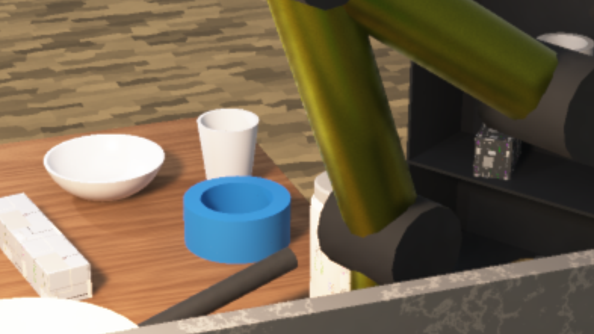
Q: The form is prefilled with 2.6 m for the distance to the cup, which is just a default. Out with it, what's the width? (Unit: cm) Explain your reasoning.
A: Depth ≈ 163.0 cm
Edges: (201, 145), (254, 141)
Size in the image = √((254 - 201)² + (145 - 141)²) = 53 px
Focal length ≈ 1480 px
Real size = depth × size in the image / focal length = 163.0 × 53 / 1480 = 5.8 cm
